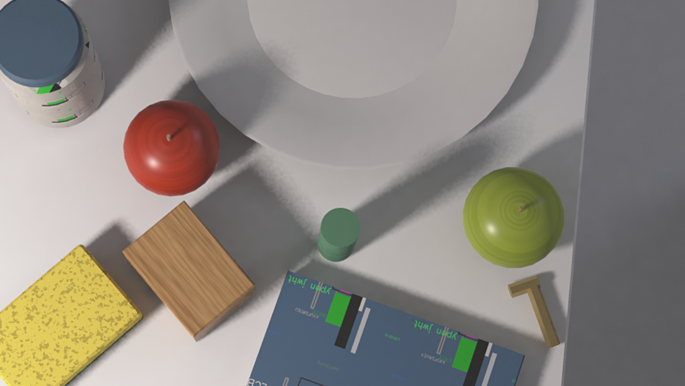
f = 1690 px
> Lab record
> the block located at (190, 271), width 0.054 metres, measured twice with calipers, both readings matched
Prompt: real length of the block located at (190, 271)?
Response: 0.077 metres

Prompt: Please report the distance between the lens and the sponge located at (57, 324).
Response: 1.131 metres

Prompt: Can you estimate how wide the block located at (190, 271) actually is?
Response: 0.054 metres

